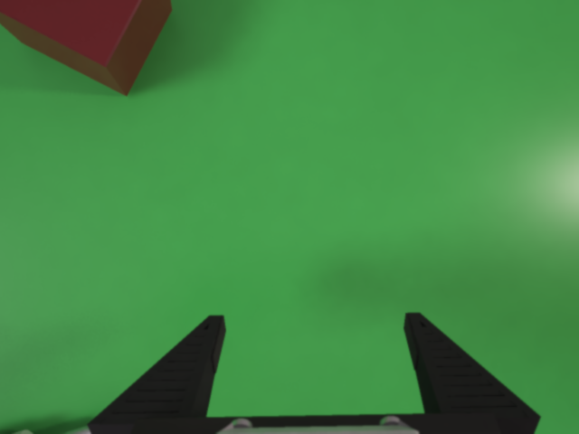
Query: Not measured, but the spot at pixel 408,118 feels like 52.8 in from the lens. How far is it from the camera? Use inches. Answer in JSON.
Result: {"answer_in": 8.3}
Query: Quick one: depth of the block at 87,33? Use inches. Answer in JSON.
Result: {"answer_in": 5.6}
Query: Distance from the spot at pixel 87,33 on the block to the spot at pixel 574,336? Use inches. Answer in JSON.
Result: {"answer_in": 10.9}
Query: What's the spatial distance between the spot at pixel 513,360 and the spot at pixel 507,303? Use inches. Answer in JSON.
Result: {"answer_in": 1.3}
